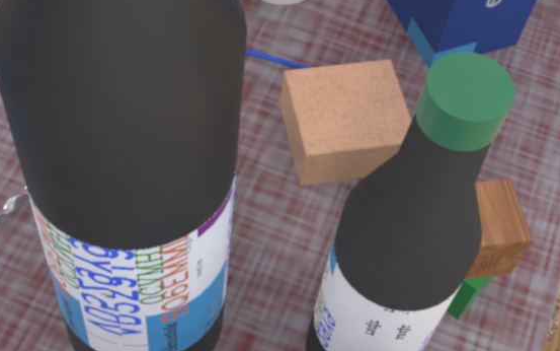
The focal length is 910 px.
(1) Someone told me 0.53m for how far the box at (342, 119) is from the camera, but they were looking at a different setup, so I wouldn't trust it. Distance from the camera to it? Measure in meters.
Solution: 0.548
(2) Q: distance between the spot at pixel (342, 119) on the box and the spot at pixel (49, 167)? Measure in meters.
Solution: 0.264
